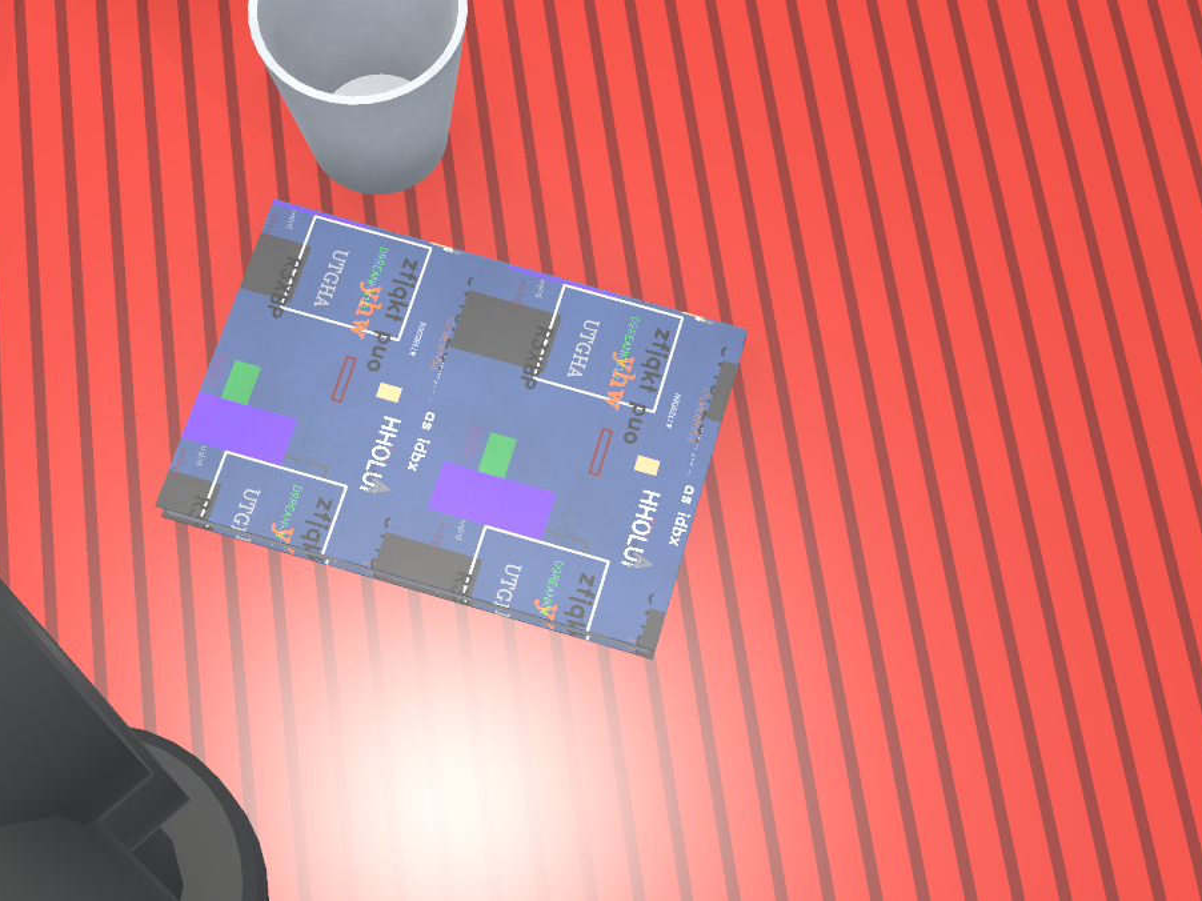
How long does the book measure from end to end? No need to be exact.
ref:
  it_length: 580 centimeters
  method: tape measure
I think there's been a mix-up: it looks like 17 centimeters, not 580 centimeters.
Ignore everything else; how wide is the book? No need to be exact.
roughly 12 centimeters
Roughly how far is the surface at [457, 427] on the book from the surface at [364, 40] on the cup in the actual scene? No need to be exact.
roughly 15 centimeters
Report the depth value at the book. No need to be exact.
roughly 73 centimeters
